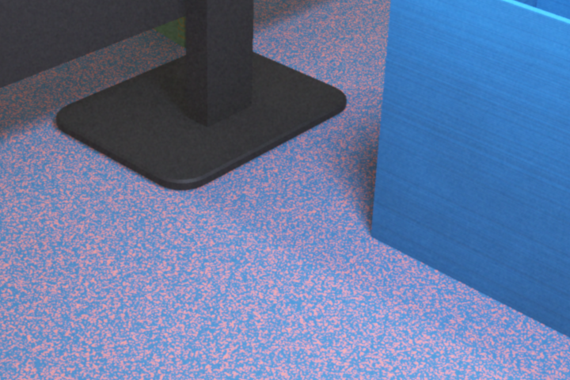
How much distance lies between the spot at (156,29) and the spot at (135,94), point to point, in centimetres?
roughly 15.5 centimetres
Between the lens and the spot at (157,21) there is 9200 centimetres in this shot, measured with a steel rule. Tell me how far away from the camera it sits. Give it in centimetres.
I think there's been a mix-up: it looks like 95 centimetres, not 9200 centimetres.
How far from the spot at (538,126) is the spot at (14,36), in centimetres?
roughly 37.4 centimetres
